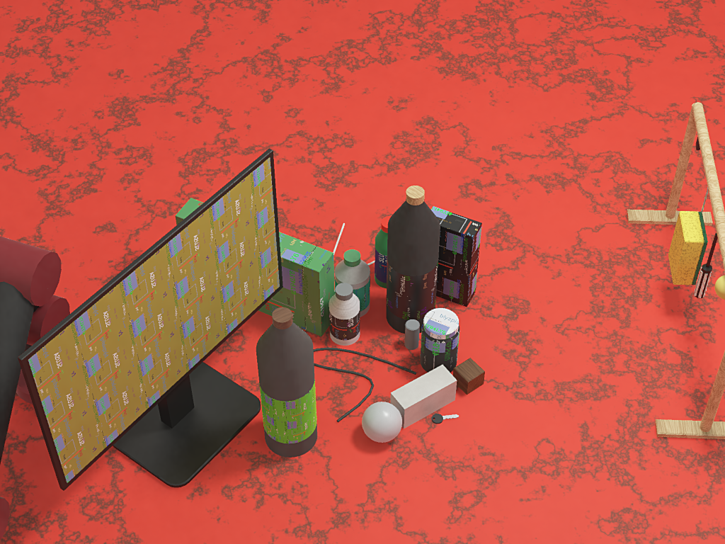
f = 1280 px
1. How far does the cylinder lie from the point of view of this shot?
2.22 meters
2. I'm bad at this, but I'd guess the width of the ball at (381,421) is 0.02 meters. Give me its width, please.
0.06 meters
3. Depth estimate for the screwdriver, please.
2.13 meters
